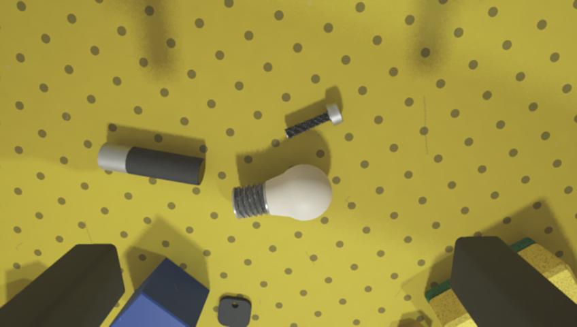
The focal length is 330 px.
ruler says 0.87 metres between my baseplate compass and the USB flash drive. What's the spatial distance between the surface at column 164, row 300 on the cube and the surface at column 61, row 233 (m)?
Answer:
0.08
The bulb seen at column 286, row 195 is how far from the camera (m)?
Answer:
0.15
